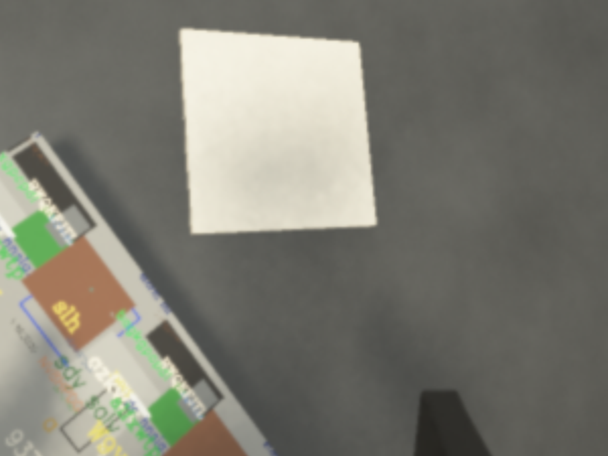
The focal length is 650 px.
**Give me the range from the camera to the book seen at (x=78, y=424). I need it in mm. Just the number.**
187

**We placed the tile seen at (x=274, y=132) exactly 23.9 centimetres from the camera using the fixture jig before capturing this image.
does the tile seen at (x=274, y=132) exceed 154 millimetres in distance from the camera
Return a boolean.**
true

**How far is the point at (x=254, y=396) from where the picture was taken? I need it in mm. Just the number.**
230

